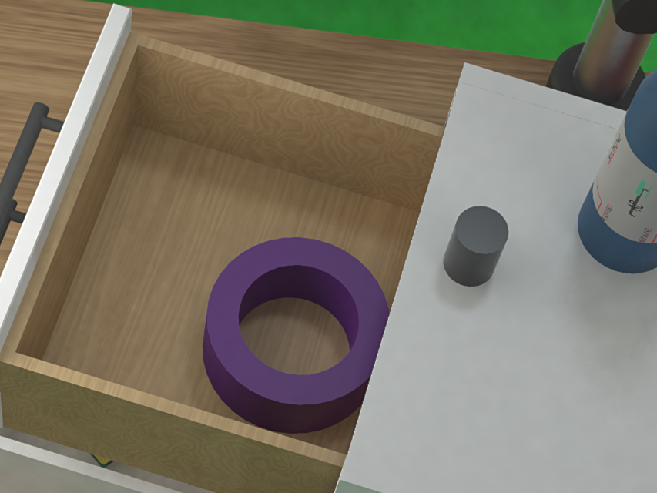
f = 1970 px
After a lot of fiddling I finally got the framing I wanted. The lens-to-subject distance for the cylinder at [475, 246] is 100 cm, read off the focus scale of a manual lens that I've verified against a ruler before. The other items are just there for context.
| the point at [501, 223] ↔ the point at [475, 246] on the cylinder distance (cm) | 2 |
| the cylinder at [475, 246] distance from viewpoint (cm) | 100 |
